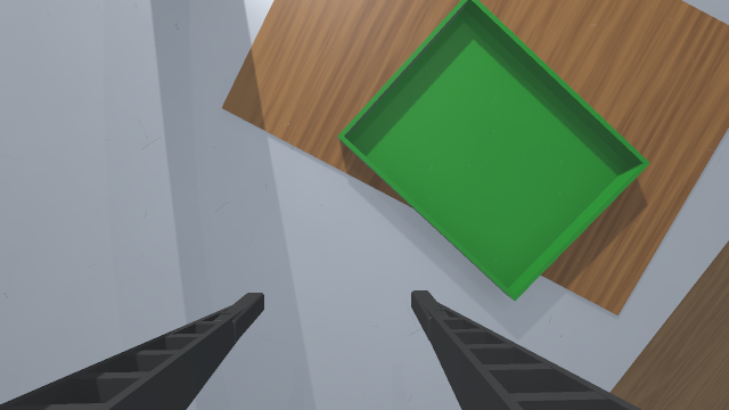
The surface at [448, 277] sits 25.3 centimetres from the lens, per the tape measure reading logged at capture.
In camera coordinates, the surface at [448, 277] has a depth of 25.3 centimetres.
